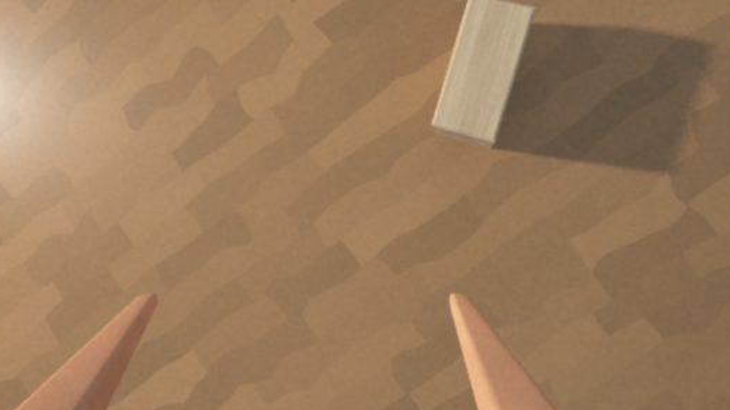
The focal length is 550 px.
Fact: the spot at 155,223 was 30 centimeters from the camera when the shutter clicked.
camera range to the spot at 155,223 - 30 centimeters
